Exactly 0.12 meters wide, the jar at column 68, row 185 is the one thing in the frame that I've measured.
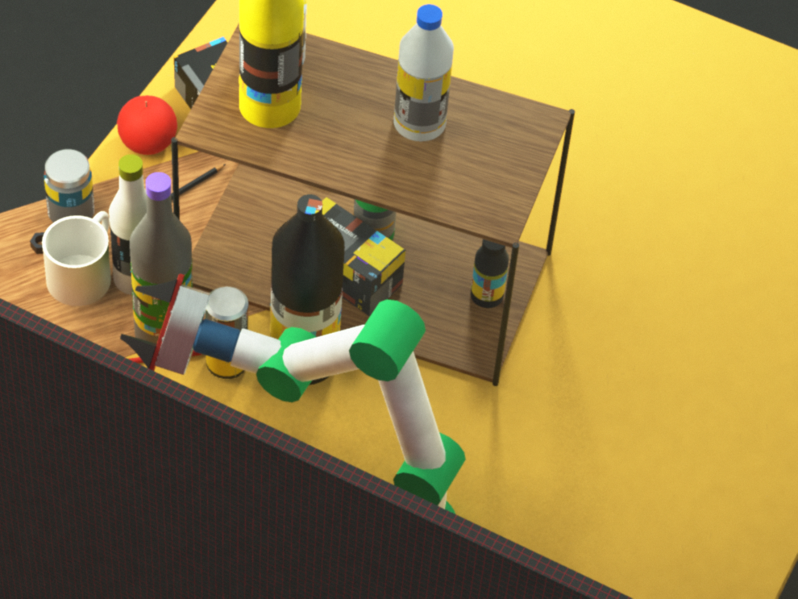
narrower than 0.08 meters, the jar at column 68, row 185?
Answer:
No.
